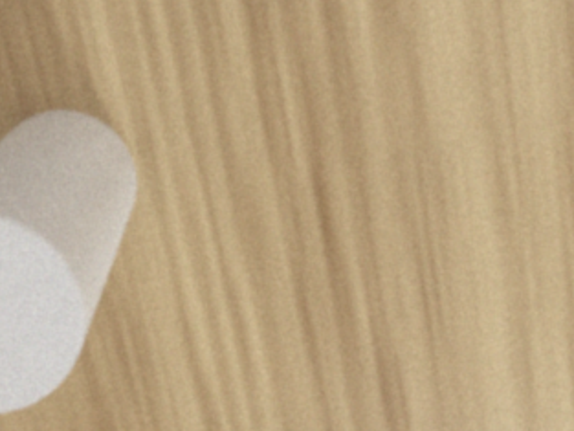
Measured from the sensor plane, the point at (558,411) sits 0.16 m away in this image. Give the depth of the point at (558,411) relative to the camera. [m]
0.16 m
